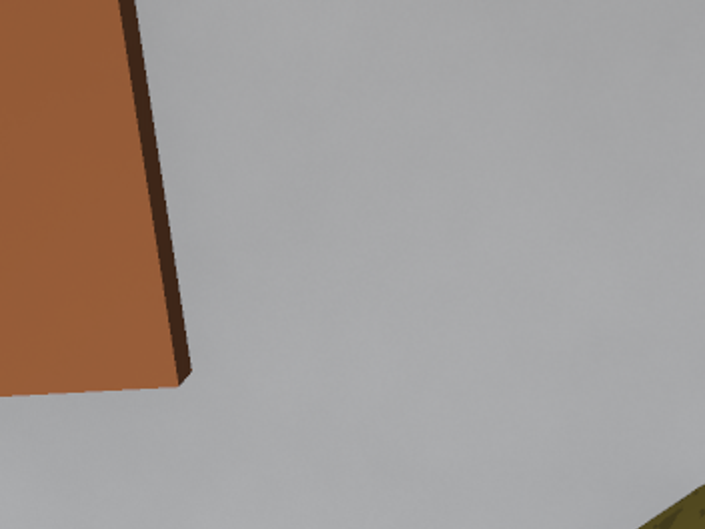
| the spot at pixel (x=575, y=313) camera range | 22.6 cm |
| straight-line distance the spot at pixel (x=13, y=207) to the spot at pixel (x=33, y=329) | 2.5 cm |
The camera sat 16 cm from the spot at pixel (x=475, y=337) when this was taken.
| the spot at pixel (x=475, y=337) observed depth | 16 cm |
